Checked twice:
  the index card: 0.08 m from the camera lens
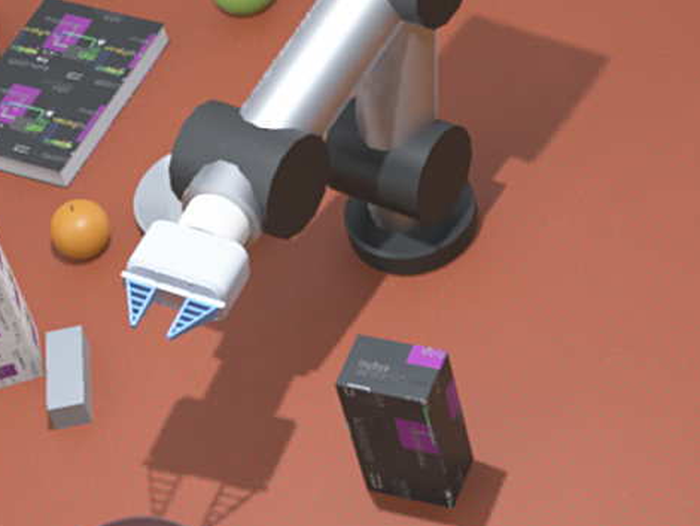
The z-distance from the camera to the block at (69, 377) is 2.55 m.
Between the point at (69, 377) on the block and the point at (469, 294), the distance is 0.42 m.
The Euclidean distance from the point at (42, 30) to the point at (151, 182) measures 0.29 m.
